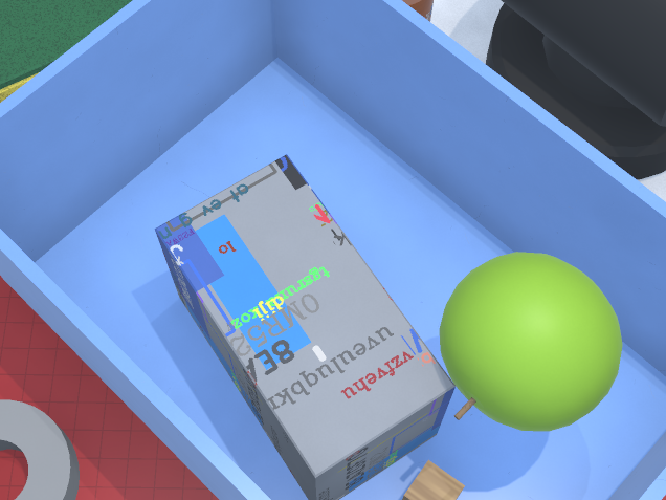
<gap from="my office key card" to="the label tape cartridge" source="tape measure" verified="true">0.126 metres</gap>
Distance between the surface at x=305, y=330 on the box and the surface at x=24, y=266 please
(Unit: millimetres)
115
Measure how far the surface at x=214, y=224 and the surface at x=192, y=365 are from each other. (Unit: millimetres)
93
